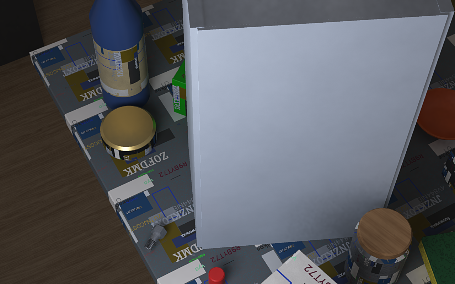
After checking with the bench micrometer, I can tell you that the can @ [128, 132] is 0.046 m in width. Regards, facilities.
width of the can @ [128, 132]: 0.046 m
